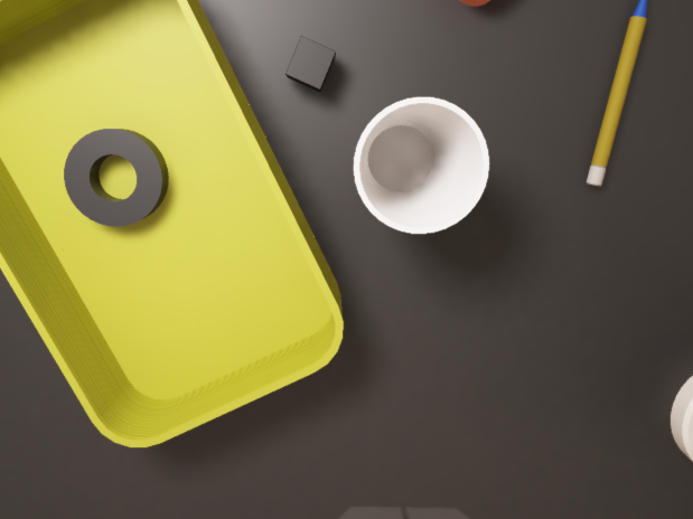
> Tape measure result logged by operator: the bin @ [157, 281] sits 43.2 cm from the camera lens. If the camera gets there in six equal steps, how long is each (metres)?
0.072
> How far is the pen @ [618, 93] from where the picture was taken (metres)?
0.411
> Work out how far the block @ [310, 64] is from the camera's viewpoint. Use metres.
0.384
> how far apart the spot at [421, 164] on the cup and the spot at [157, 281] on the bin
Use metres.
0.19
